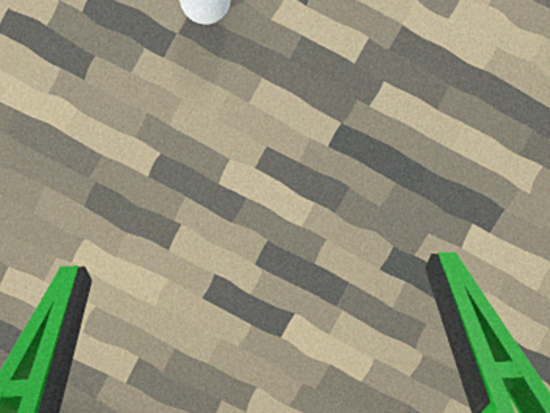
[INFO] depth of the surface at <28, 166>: 0.299 meters
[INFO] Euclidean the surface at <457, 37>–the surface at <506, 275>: 0.16 meters
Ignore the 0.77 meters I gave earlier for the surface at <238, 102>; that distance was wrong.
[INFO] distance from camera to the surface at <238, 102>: 0.302 meters
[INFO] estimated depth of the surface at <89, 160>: 0.301 meters
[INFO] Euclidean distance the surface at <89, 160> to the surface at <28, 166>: 0.039 meters
